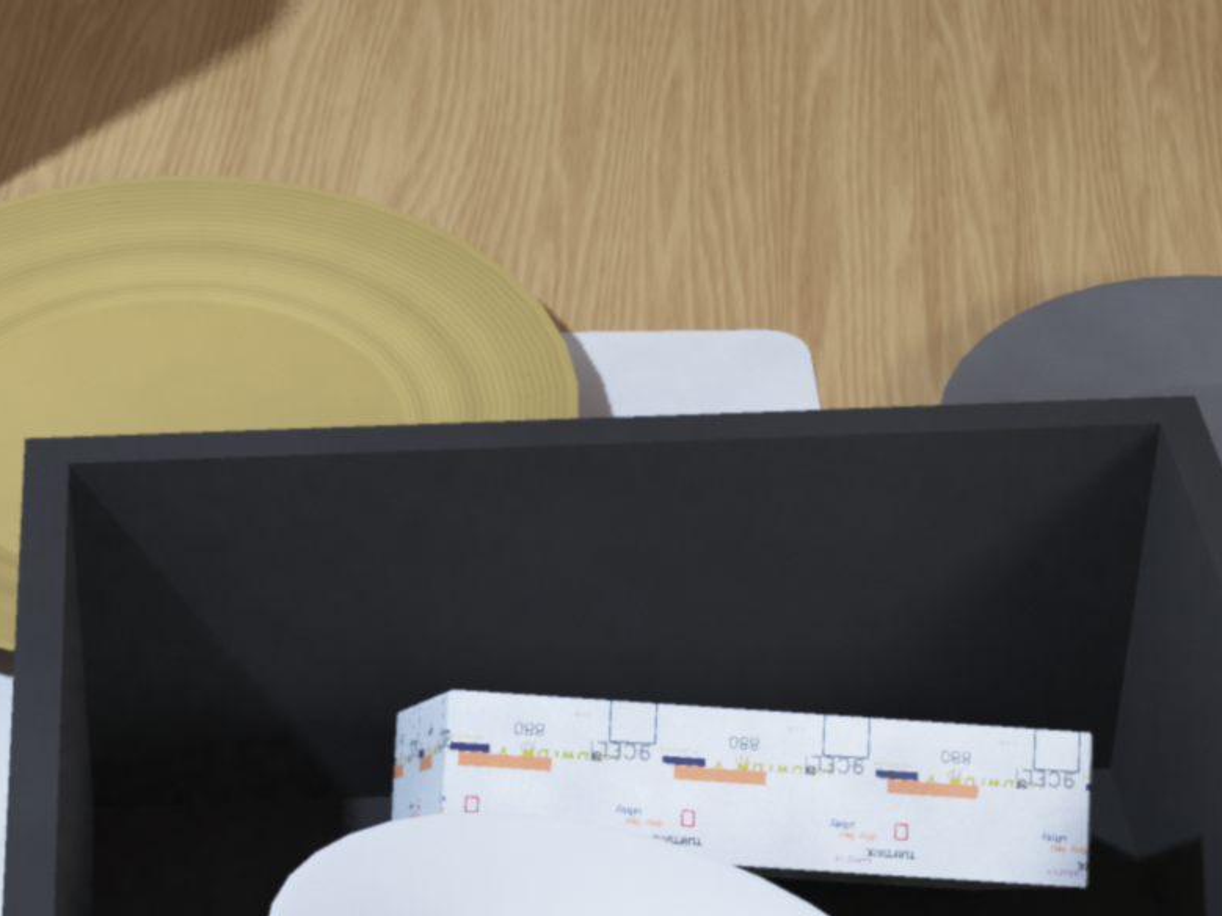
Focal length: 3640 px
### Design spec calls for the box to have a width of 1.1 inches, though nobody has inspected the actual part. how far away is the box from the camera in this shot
33.8 inches

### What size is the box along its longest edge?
6.7 inches

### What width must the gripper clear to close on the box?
1.5 inches

